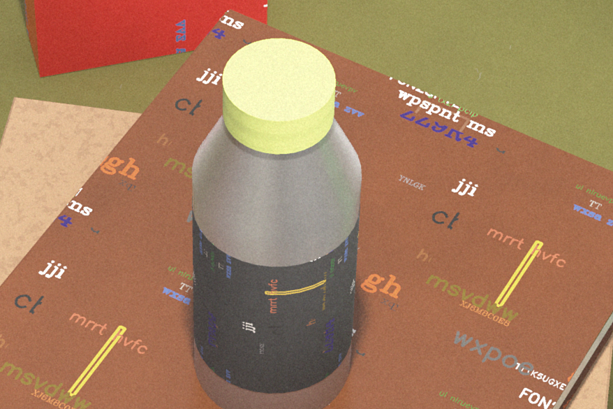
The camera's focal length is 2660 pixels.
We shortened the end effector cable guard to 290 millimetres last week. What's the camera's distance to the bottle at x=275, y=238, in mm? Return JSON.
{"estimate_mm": 721}
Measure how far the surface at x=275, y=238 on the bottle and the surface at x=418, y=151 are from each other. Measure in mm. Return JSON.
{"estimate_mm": 146}
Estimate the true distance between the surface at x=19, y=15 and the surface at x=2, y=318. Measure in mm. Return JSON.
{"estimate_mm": 258}
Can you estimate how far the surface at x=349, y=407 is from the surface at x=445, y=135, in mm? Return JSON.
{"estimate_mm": 113}
